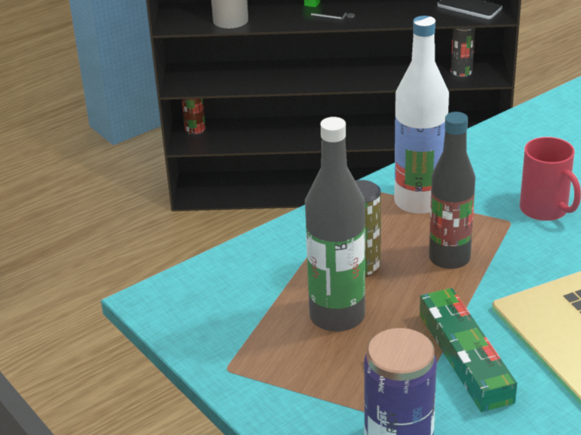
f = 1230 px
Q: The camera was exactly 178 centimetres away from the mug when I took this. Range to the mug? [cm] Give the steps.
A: Depth ≈ 178.0 cm (from the question)
There's nothing to calculate: the depth is 178.0 cm.
